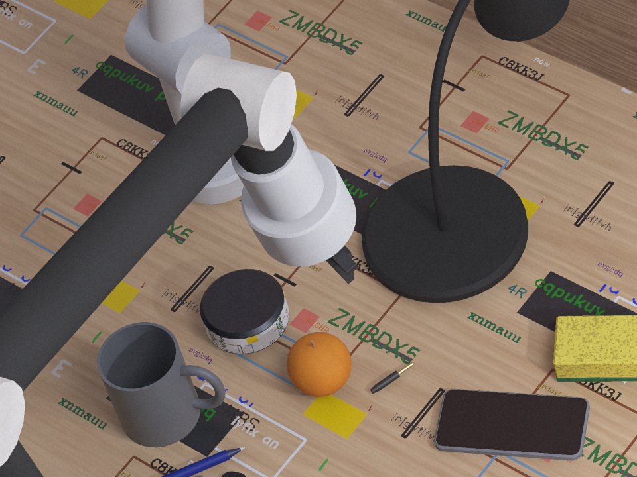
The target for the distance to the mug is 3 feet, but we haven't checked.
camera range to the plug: 8 feet
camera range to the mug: 8 feet
